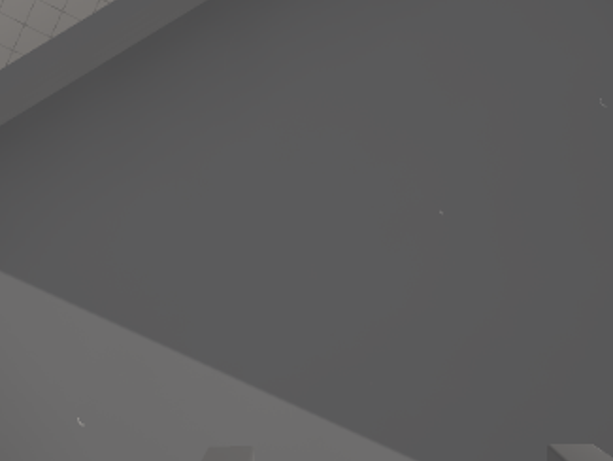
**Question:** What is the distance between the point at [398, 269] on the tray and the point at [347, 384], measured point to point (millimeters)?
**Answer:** 40

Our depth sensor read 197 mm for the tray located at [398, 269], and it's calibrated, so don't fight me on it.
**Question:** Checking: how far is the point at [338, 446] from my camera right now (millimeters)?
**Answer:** 196

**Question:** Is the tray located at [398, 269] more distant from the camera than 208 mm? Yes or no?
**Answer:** No.

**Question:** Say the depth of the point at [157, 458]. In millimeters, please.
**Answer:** 194

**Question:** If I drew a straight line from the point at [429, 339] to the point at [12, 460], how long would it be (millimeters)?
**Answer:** 124

